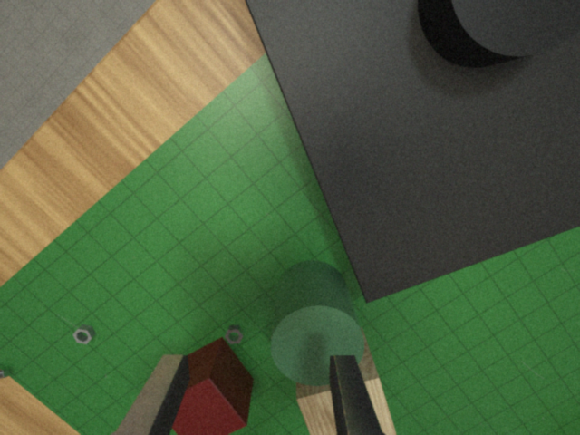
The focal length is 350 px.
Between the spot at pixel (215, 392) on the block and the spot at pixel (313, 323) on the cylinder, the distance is 7.2 cm.
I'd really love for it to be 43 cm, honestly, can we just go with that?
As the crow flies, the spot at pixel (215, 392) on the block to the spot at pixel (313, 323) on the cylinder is 7.2 cm.
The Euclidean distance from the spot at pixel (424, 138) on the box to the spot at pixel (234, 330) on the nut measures 14.7 cm.
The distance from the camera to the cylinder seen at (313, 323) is 15.2 cm.
